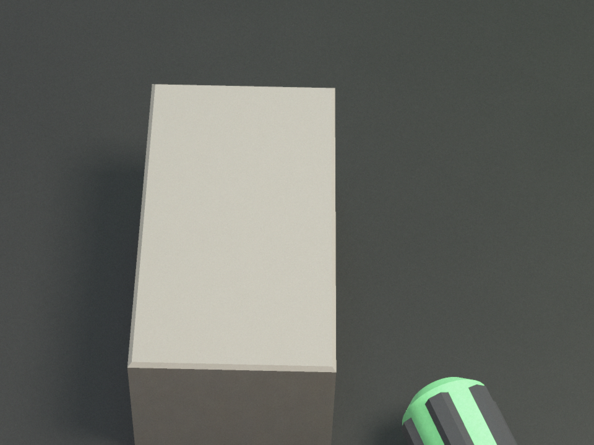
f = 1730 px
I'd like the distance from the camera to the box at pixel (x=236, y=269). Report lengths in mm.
Approximately 346mm.
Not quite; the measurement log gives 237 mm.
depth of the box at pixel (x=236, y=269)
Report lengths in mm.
It's 237mm.
